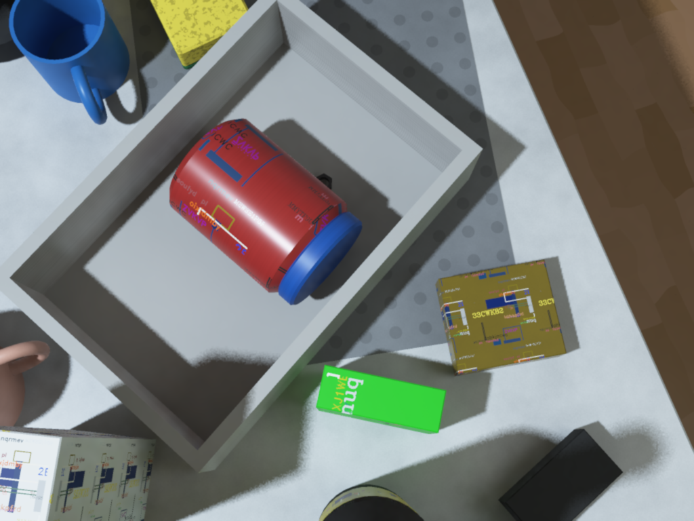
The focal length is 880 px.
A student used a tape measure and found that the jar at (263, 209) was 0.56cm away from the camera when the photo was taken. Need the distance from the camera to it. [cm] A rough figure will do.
I think there's been a mix-up: it looks like 61cm, not 0.56cm.
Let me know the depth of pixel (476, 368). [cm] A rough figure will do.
65cm.
